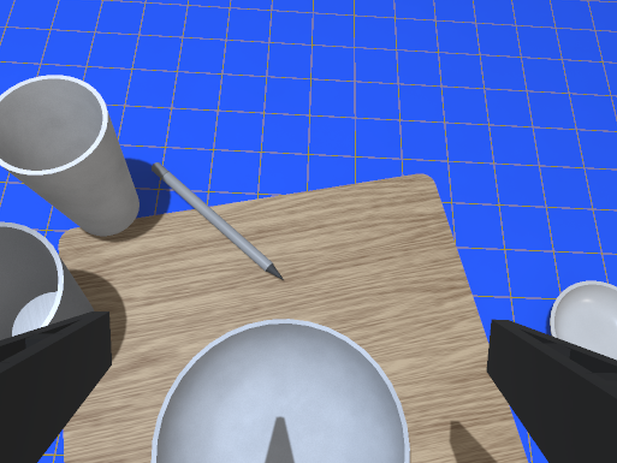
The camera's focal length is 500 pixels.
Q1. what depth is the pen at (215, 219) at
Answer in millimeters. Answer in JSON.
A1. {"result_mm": 405}

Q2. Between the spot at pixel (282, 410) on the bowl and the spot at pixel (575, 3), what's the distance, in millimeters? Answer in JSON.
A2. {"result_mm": 510}

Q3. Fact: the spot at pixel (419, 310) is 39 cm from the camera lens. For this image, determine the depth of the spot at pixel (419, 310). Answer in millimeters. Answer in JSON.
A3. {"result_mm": 390}

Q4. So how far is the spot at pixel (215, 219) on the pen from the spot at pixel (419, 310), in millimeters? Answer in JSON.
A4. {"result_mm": 176}

